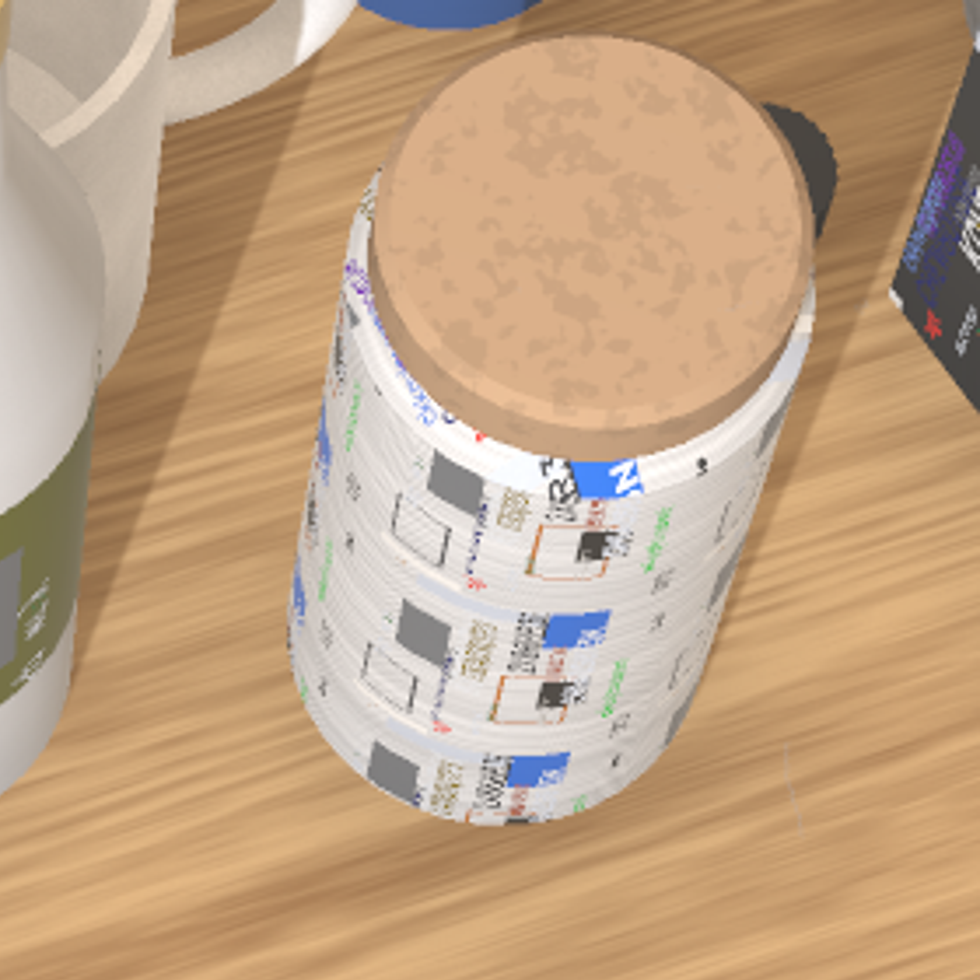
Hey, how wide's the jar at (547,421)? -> 0.063 m
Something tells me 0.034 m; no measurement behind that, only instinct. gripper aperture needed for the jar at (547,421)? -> 0.063 m
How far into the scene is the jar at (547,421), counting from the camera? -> 0.91 m
